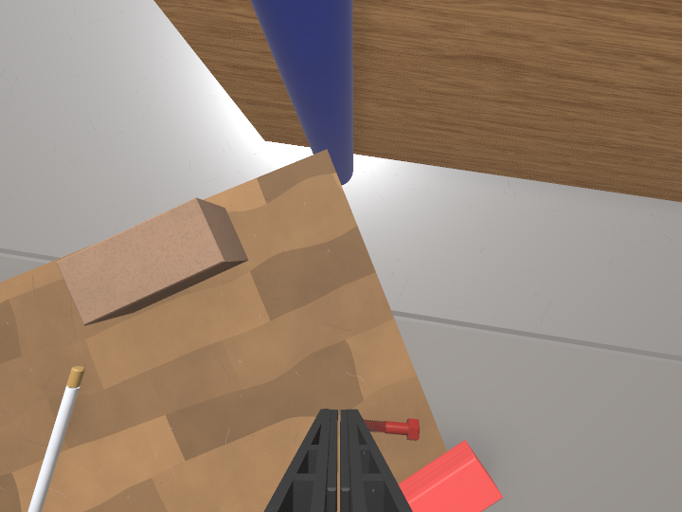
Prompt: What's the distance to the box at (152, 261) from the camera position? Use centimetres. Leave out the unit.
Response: 21.8

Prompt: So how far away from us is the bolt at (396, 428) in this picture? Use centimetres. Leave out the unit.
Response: 25.6

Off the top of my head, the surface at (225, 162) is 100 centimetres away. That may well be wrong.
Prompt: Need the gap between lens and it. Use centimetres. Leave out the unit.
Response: 108.9

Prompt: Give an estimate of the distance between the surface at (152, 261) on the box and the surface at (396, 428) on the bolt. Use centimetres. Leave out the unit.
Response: 18.3

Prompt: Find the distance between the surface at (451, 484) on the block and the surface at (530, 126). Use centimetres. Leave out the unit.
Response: 64.4

